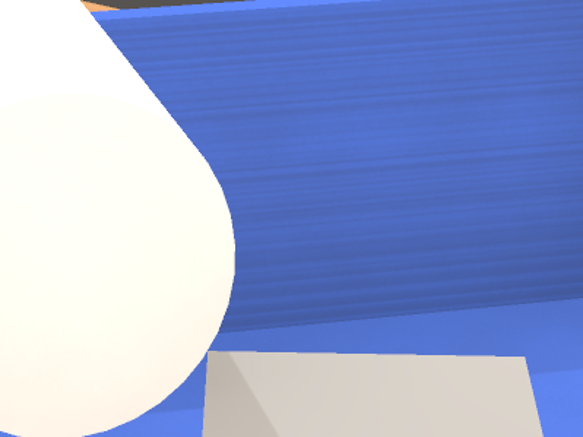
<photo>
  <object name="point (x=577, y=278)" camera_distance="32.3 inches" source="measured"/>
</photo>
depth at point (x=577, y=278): 32.3 inches
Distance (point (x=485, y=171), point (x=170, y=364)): 10 inches
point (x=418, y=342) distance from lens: 30.9 inches
